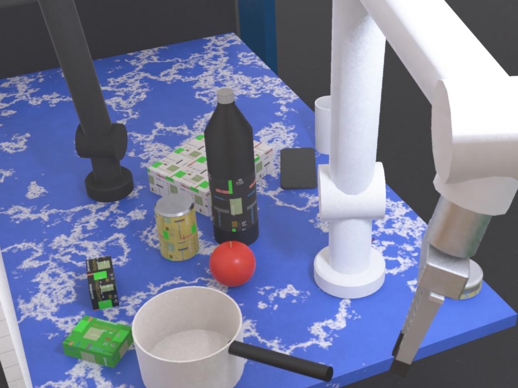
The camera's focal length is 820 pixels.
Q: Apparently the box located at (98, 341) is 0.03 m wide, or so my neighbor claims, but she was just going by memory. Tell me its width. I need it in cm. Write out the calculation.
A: Distance from the camera: about 133.6 cm
Edge pixels: (70, 333), (127, 348)
Apparent size = sqrt((127 - 70)^2 + (348 - 333)^2) = 59 px
Physical size = distance from the camera * apparent size / focal length = 133.6 * 59 / 820 = 9.6 cm
